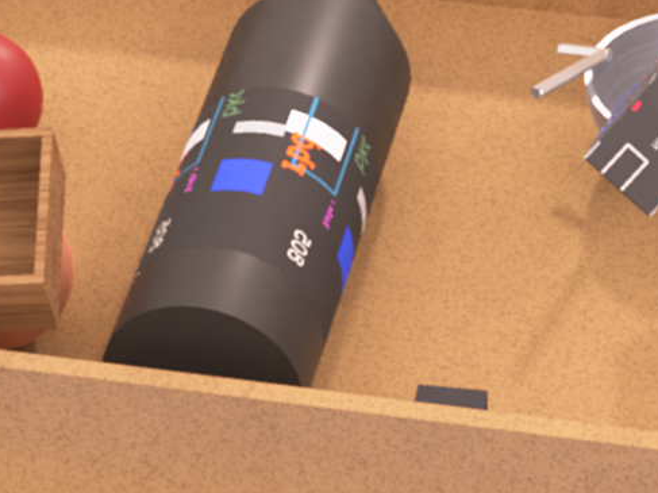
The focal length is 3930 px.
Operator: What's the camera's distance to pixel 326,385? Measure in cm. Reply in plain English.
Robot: Approximately 173 cm.
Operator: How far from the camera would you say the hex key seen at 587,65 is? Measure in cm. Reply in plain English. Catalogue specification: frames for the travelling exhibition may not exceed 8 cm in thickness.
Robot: 181 cm or so.
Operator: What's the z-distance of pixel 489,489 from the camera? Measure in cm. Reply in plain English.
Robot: 162 cm or so.
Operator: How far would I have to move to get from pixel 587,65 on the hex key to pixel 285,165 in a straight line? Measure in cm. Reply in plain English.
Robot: They're about 17 cm apart.
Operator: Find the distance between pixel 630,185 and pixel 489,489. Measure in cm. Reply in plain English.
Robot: About 14 cm apart.
